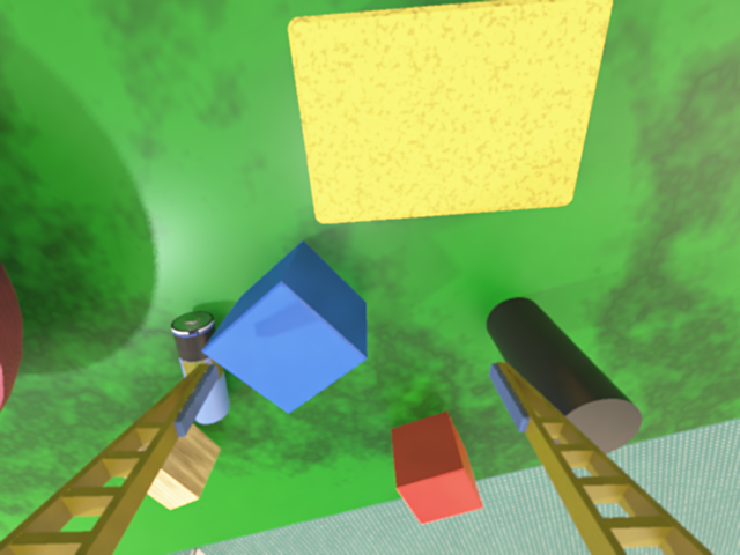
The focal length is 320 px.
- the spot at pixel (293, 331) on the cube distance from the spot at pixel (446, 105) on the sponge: 103 millimetres
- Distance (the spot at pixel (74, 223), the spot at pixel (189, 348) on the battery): 86 millimetres
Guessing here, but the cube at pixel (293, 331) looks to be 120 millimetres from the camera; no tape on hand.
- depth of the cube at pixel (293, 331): 132 millimetres
